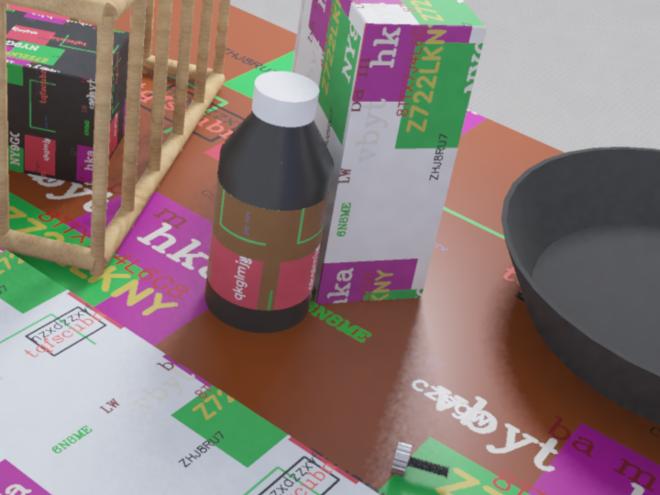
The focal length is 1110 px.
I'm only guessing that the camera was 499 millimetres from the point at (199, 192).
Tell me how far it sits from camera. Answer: around 661 millimetres
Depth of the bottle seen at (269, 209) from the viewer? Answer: around 520 millimetres
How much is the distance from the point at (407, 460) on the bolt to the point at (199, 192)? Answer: around 241 millimetres
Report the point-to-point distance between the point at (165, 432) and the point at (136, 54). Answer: around 196 millimetres
